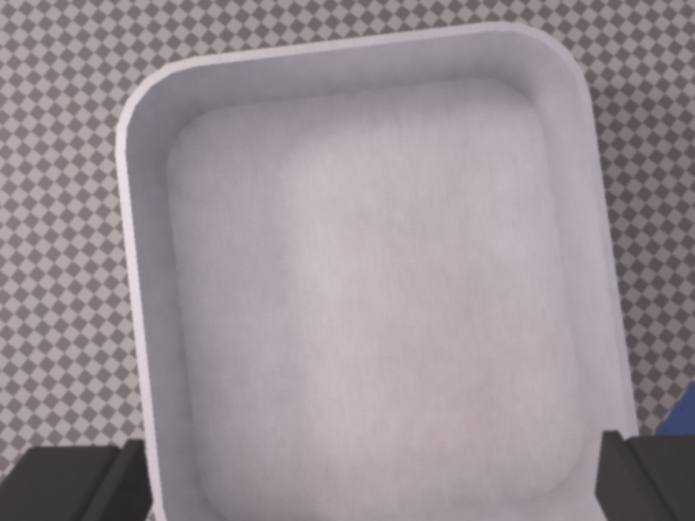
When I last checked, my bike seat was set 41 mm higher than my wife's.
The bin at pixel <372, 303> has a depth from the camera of 476 mm.
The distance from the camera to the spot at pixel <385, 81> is 471 mm.
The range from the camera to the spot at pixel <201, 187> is 485 mm.
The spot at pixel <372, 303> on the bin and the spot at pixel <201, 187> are 150 mm apart.
